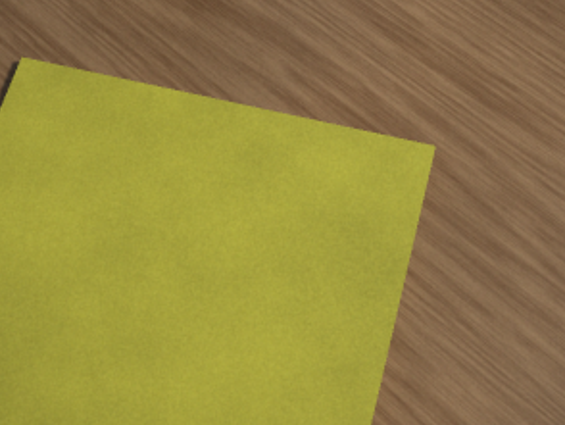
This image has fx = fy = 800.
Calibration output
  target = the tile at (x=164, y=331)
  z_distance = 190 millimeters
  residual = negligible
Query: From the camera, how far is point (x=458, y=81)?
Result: Around 212 millimeters.
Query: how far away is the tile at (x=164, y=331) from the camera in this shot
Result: 190 millimeters.
